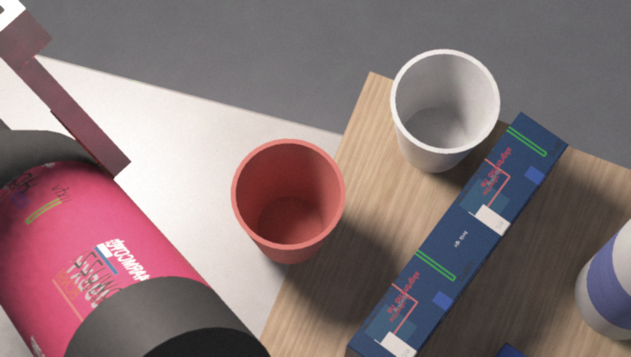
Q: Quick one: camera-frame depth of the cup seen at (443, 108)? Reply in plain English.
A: It's 93.6cm away.
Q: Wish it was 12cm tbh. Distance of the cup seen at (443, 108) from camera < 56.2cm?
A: no
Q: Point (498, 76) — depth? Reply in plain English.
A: 165cm from the camera.
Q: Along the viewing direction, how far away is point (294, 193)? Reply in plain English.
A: Roughly 91.4cm.
